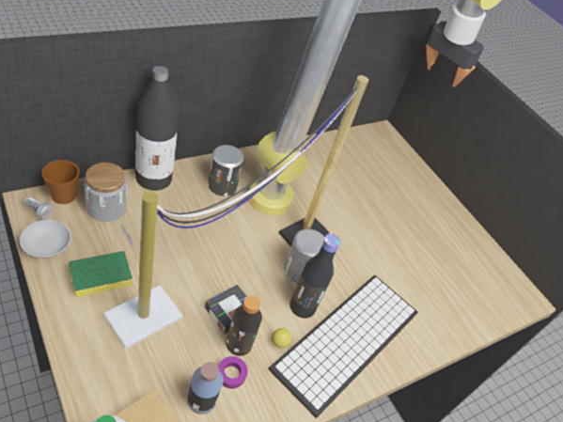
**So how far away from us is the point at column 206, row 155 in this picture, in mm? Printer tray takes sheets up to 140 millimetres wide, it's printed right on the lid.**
It's about 1432 millimetres away.

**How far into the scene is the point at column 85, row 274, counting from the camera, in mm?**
Roughly 1085 millimetres from the viewpoint.

